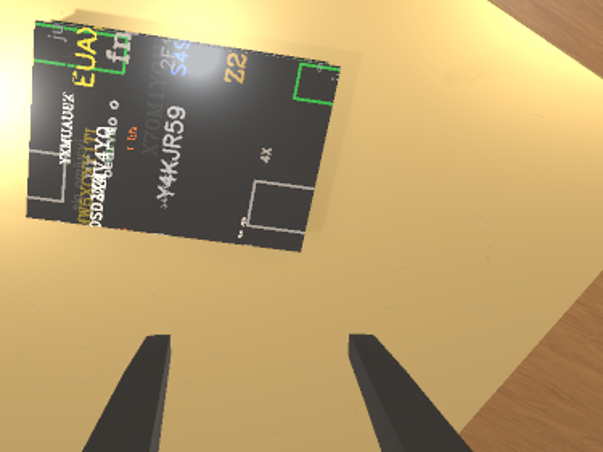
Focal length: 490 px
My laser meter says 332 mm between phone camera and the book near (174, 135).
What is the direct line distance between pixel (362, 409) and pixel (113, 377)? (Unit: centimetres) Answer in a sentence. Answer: It comes to 23.6 cm.
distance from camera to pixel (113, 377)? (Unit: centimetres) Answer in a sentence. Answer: The depth is 44.7 cm.
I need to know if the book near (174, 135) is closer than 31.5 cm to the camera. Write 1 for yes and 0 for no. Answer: 0
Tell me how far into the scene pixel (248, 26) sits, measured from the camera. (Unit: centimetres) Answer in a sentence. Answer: It's 34.5 cm away.
